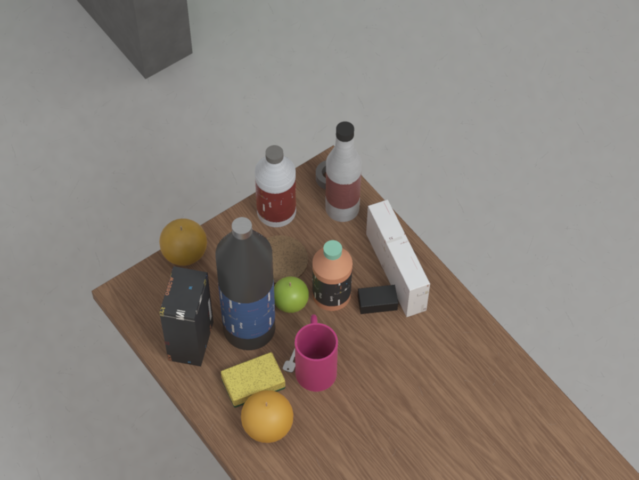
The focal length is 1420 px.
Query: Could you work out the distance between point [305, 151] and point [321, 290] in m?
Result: 1.21 m
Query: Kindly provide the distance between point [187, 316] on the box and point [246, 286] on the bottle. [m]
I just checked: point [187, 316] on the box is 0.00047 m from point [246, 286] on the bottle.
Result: 0.00047 m can't be right. It looks like about 0.11 m.
